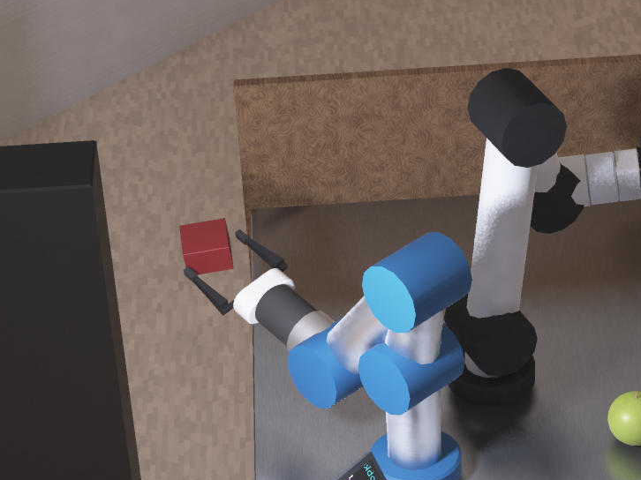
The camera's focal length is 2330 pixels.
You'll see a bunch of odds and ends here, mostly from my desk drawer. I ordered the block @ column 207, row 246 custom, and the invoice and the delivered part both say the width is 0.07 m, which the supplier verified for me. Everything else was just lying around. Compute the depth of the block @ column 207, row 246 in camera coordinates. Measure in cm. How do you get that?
True size = 7.0 cm, as given
Opposite edges: (182, 251), (230, 243)
Apparent size = √((230 - 182)² + (251 - 243)²) = 49 px
Distance = focal length · true size / apparent size = 2330 · 7.0 / 49 = 332.9 cm
